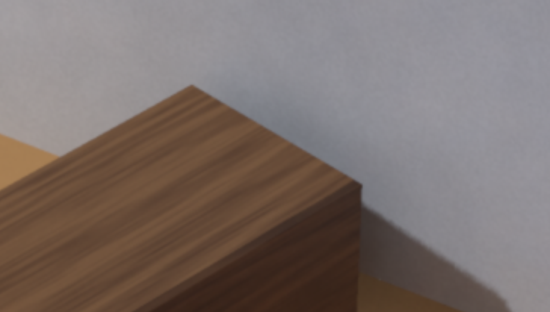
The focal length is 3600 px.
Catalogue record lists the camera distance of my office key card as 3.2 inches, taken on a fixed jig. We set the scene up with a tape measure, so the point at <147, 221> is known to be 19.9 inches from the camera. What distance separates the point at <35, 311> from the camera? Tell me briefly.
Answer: That's 19.2 inches.
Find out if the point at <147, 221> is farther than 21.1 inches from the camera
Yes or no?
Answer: No
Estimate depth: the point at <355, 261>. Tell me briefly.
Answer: Depth: 20.6 inches.
